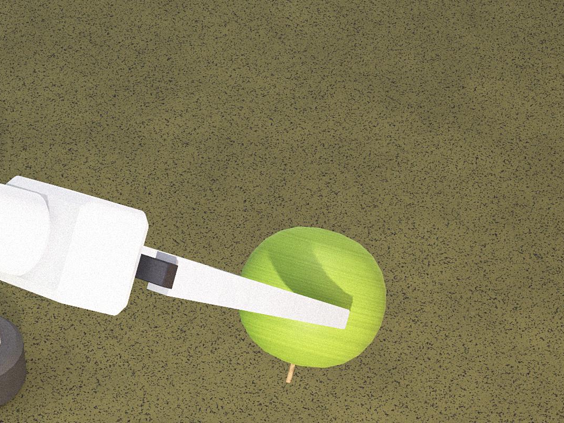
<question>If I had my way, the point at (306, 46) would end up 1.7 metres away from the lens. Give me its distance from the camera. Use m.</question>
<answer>1.92 metres</answer>
